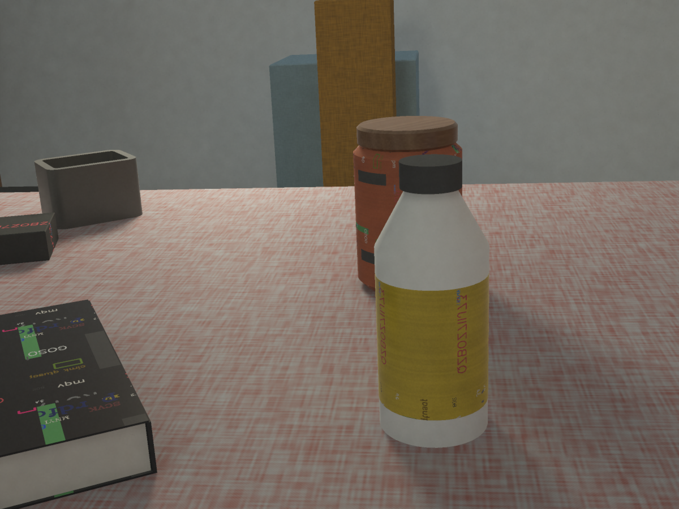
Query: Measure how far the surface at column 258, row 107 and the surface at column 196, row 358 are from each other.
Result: ~3630 millimetres
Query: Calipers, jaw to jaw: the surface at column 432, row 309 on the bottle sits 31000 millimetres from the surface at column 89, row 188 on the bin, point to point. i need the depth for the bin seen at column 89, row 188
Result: ~851 millimetres
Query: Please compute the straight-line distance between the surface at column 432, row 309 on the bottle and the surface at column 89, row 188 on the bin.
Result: Roughly 550 millimetres. The 31000 millimetres figure must have the wrong number or unit.
